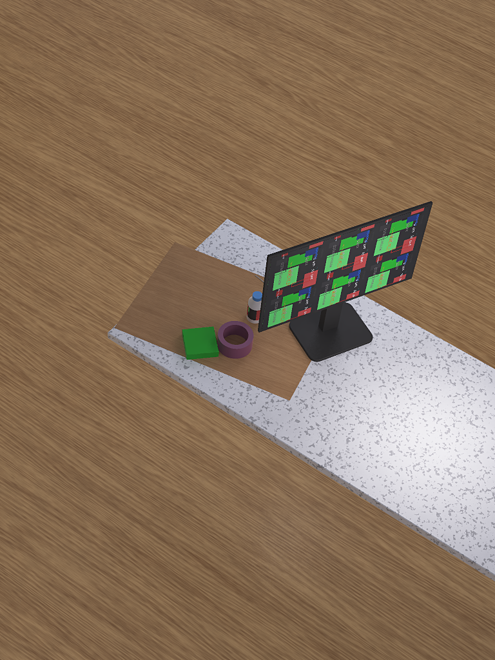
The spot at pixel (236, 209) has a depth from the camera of 5.06 metres.
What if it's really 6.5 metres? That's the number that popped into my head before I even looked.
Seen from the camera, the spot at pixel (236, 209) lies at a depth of 5.06 metres.
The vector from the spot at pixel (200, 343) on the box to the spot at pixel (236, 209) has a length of 1.8 metres.
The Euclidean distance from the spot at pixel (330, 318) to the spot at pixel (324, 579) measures 1.06 metres.
